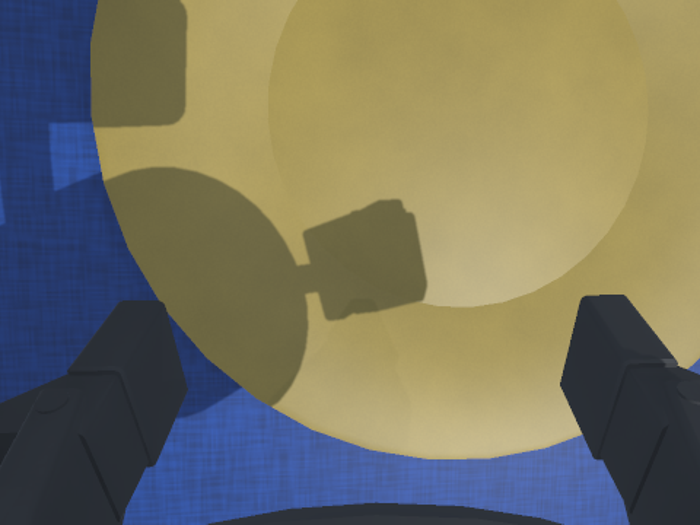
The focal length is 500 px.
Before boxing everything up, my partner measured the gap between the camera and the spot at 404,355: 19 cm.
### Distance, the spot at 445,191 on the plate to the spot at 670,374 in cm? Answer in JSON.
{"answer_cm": 12}

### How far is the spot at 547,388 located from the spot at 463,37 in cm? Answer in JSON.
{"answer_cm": 13.9}

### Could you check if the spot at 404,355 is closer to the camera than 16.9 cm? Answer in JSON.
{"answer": false}

